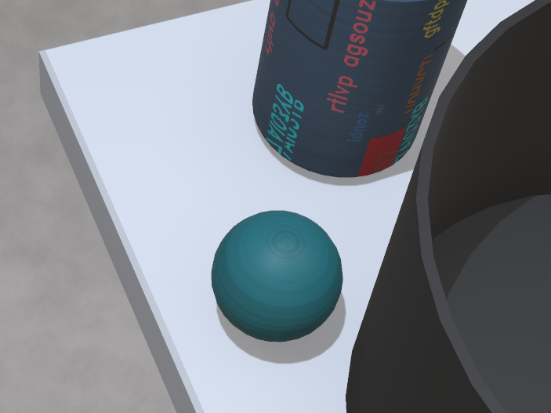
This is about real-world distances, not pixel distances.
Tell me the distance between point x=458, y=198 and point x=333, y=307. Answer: It's about 64 mm.
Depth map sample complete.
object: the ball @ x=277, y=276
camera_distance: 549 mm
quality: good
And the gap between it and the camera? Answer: The depth is 549 mm.
